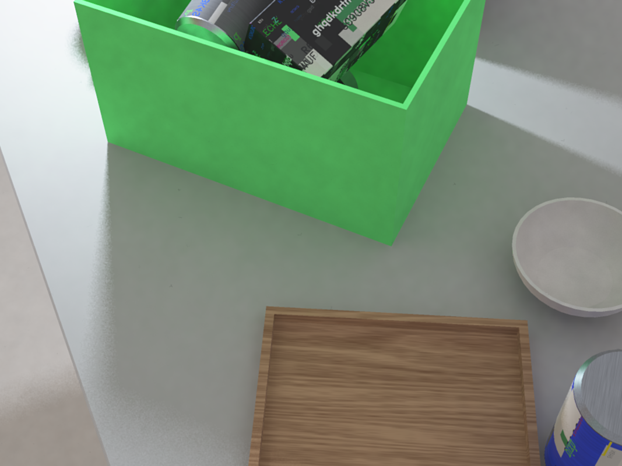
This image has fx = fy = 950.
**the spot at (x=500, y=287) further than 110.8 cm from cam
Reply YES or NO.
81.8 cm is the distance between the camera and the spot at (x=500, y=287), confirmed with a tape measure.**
NO

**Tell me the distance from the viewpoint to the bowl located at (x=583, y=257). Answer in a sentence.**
That's 83.3 cm.

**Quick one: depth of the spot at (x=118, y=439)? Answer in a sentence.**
It's 73 cm away.

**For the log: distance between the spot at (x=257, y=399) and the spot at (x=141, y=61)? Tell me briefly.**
30.5 cm

